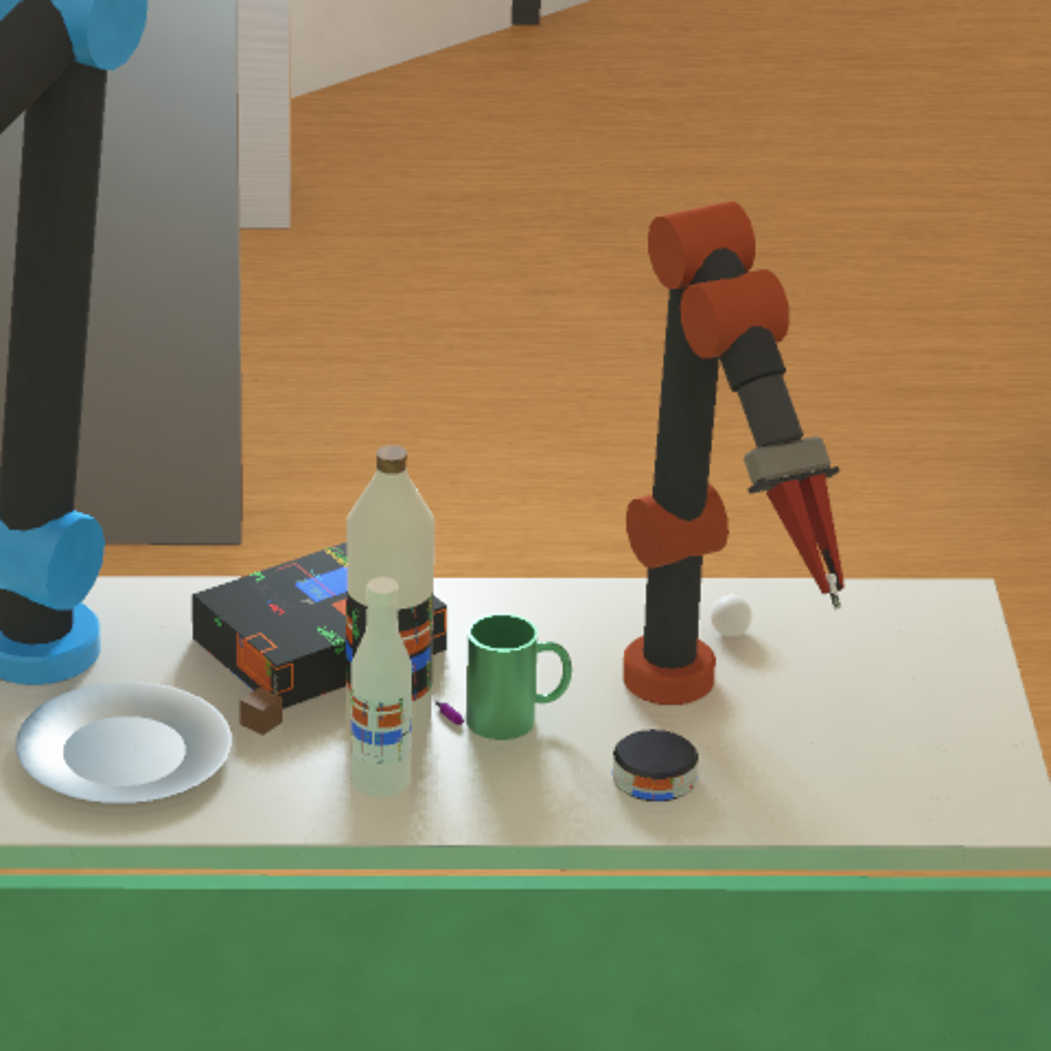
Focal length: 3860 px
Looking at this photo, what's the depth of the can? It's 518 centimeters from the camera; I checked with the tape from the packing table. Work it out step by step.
Distance = 518.0 cm, as given
Answer: 518.0 cm
